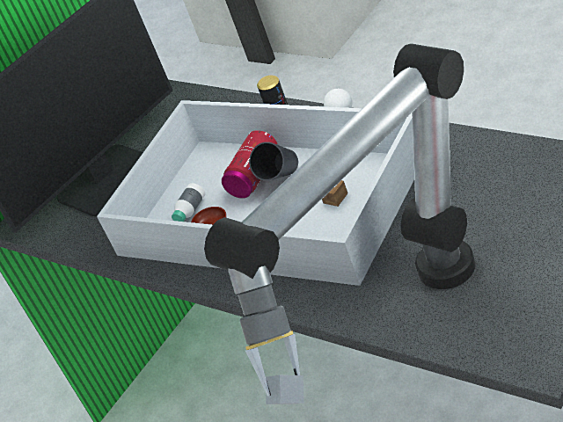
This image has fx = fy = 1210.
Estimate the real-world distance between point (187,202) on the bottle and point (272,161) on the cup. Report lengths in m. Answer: 0.21 metres
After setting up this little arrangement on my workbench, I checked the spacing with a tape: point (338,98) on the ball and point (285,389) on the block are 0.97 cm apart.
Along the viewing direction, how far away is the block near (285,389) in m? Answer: 2 metres
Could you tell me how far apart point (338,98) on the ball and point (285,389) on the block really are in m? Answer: 0.97 cm can't be right. It looks like about 0.97 metres.
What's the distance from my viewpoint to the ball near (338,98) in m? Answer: 2.79 metres
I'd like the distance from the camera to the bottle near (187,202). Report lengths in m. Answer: 2.69 metres
